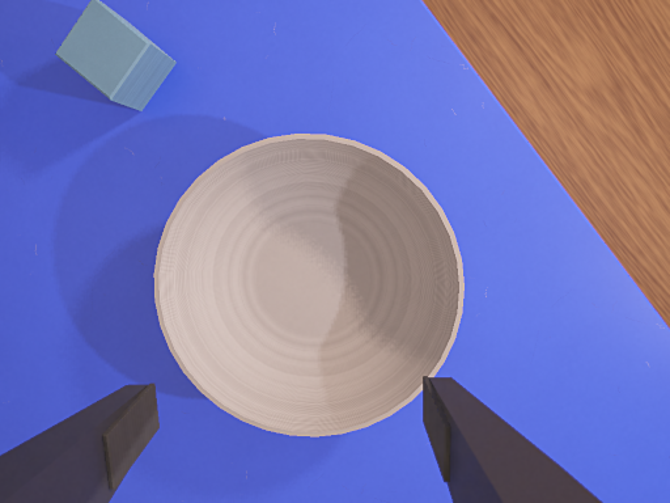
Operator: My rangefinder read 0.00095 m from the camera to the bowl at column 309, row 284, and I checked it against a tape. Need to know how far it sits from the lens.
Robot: It looks closer to 0.295 m, so I'd double-check that 0.00095 m.
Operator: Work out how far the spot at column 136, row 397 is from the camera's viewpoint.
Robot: about 0.14 m
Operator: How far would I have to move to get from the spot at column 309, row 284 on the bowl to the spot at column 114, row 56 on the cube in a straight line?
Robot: about 0.18 m
